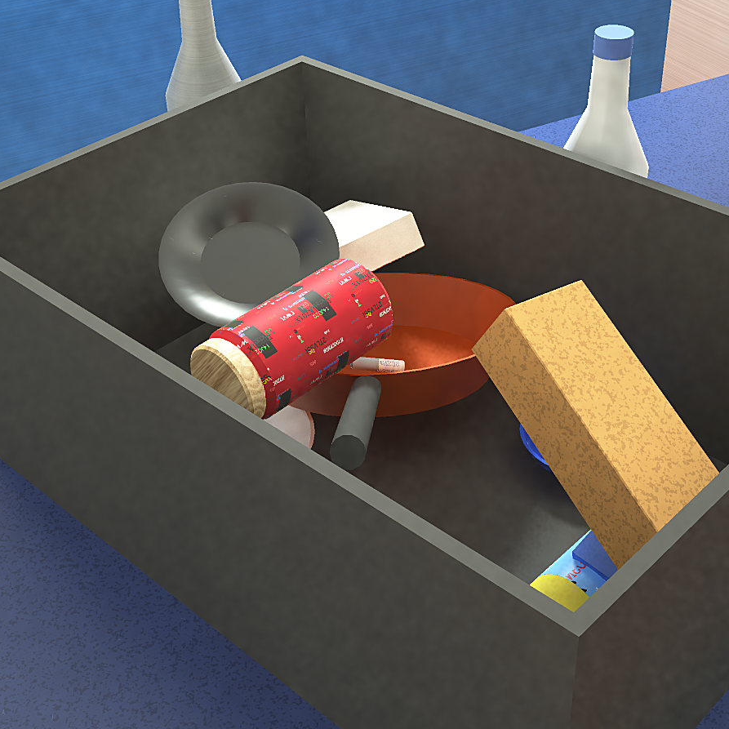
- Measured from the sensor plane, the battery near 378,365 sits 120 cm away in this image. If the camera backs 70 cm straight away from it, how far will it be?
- It works out to 190 cm.
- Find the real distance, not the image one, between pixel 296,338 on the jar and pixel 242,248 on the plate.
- Straight line: 20.3 cm.
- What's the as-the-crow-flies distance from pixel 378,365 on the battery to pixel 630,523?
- I get 36.1 cm.
